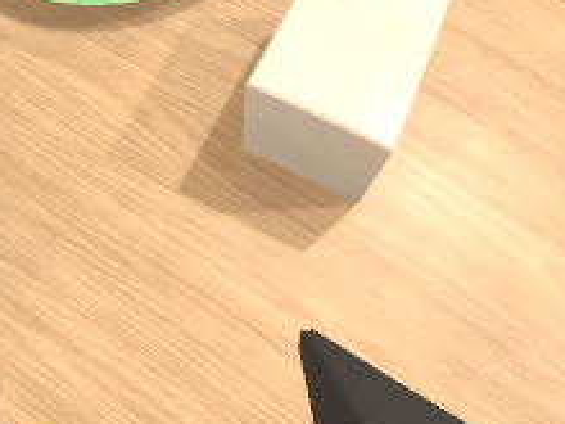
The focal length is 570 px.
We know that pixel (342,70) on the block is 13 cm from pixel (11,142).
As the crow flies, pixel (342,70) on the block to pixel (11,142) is 13 cm.
